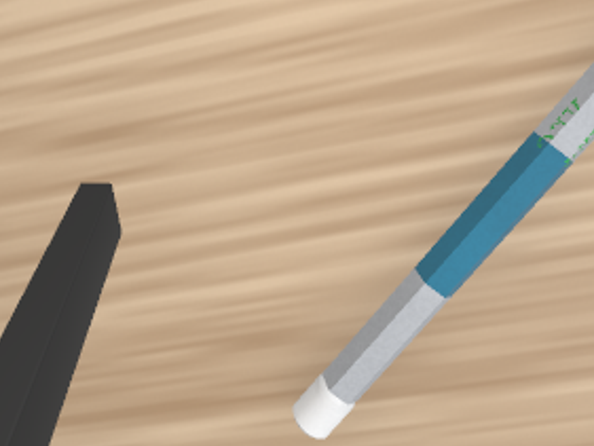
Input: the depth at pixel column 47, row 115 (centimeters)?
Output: 12.7 cm.
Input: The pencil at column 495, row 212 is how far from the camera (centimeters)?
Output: 11.2 cm.
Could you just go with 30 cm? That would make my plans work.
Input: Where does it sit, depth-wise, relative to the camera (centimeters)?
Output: 11.2 cm.
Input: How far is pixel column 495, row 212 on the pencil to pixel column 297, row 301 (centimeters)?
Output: 4.5 cm.
